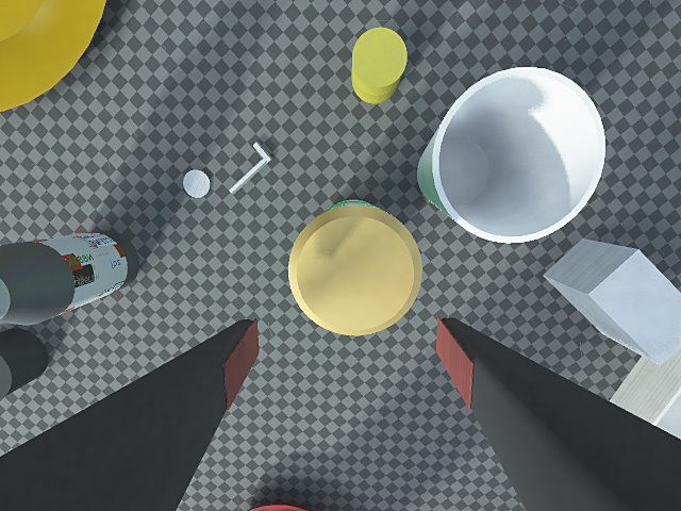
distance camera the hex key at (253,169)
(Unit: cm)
The camera is 25 centimeters from the hex key at (253,169).
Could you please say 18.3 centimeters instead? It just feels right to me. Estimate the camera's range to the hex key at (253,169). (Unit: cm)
The depth is 25 centimeters.
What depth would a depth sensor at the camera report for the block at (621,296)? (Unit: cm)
About 21.2 centimeters.
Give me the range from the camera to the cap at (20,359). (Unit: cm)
It's about 26.5 centimeters away.
